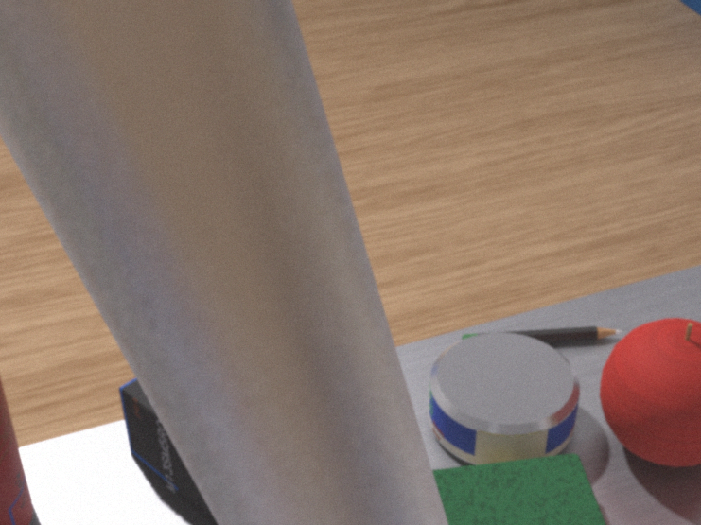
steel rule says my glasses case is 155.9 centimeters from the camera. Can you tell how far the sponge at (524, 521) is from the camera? 59.9 centimeters.
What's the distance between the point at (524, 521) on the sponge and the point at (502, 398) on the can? 8 centimeters.
